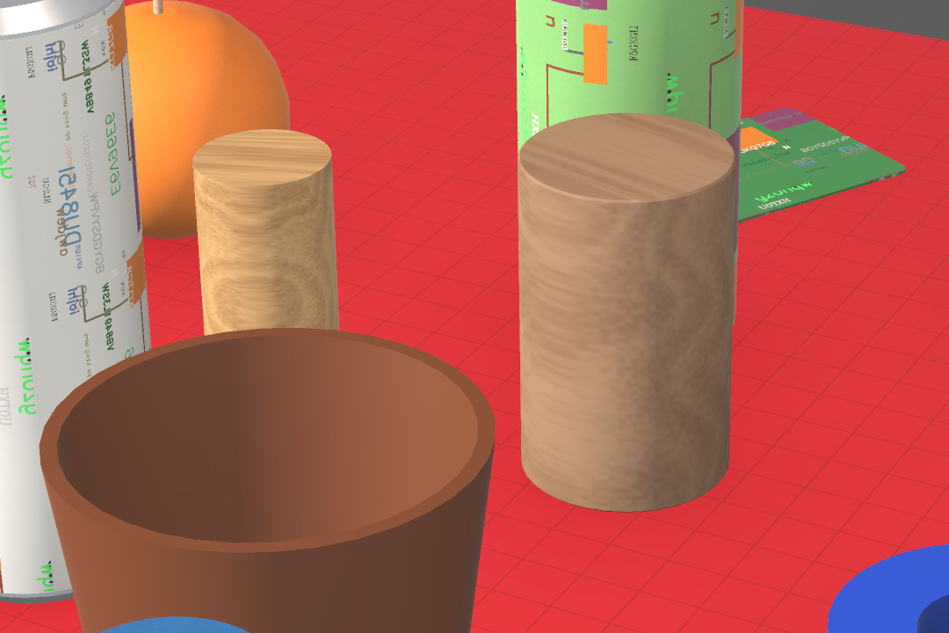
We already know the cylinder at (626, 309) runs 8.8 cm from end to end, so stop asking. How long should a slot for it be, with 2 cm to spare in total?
That would be 10.8 cm.

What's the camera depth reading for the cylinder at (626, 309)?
The camera is 61.8 cm from the cylinder at (626, 309).

